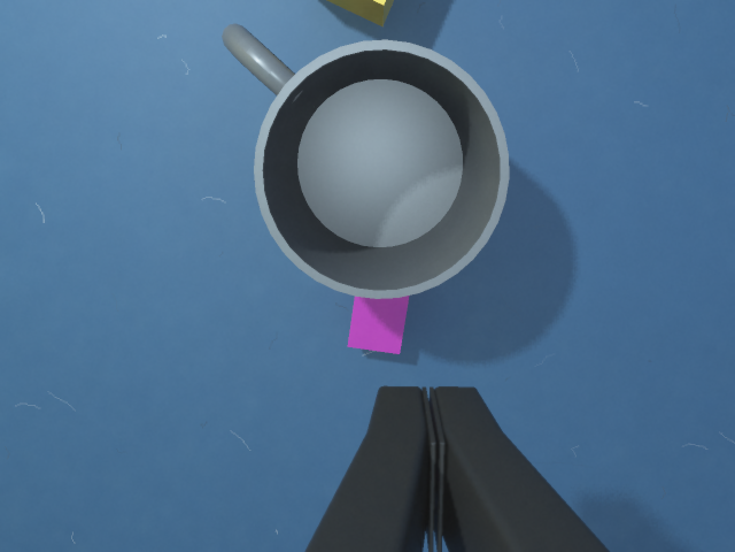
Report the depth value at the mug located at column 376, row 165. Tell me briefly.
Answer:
About 302 mm.
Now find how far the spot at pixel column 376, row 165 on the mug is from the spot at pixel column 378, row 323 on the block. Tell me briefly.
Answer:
About 76 mm, straight-line.
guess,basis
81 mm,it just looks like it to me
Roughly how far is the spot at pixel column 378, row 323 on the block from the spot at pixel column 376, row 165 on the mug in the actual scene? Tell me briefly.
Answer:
Around 76 mm, point to point.
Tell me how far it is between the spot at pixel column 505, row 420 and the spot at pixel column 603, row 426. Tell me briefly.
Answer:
Close to 52 mm.
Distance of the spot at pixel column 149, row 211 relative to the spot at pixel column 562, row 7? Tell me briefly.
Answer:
That's roughly 220 mm.
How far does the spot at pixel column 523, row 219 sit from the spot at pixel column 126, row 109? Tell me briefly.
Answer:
It comes to 200 mm.
